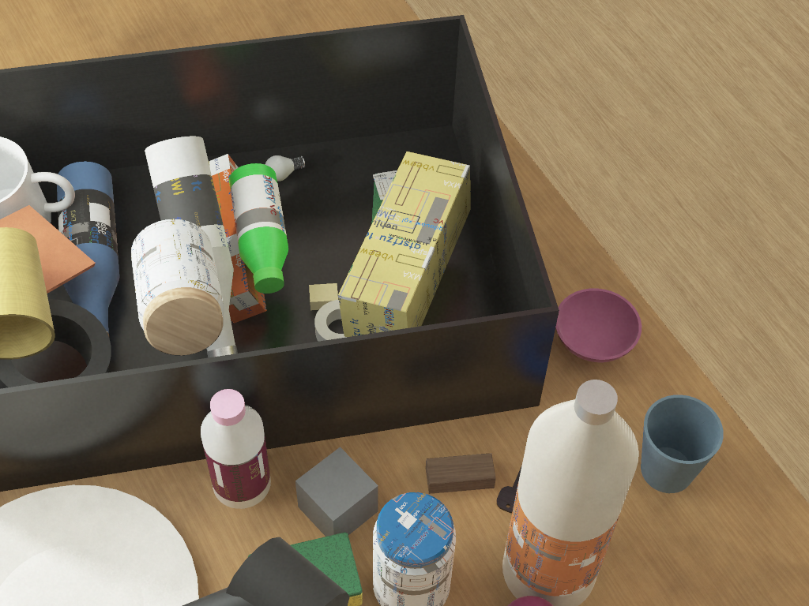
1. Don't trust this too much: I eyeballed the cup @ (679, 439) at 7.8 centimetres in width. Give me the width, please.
9.4 centimetres
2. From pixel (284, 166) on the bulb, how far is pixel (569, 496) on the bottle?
61 centimetres
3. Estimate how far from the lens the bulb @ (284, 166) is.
142.7 centimetres
